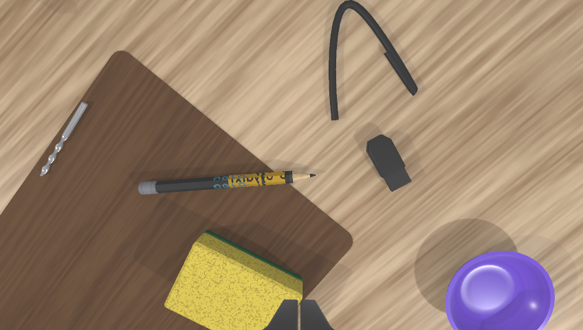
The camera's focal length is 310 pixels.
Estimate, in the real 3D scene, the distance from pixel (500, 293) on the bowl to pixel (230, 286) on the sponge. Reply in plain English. Looks like 0.209 m.
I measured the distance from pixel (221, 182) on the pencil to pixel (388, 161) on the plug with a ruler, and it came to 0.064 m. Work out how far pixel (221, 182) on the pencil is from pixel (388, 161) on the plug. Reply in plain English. You said it's 0.064 m.
